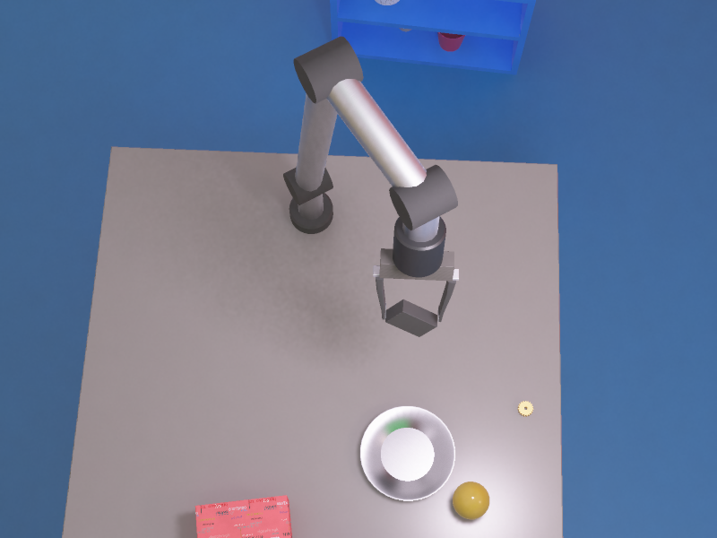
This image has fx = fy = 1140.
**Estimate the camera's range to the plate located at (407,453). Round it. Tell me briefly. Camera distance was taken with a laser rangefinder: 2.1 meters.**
2.1 meters, as you mentioned.

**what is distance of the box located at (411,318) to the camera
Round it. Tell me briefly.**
1.8 meters.

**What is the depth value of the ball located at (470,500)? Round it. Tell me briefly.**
2 meters from the camera.

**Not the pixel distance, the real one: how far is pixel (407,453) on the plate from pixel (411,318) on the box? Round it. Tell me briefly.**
It comes to 0.4 meters.

